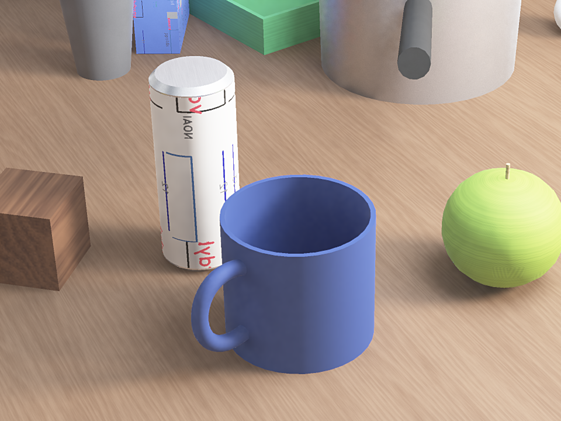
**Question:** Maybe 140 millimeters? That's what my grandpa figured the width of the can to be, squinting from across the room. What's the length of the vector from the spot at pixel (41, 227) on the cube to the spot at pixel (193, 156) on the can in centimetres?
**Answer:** My estimate is 10.6 cm.

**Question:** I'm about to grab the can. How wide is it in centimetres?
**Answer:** Looks like 5.2 cm.

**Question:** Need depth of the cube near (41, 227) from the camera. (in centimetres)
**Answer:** Close to 83.7 cm.

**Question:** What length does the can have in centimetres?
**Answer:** Estimated 14 cm.

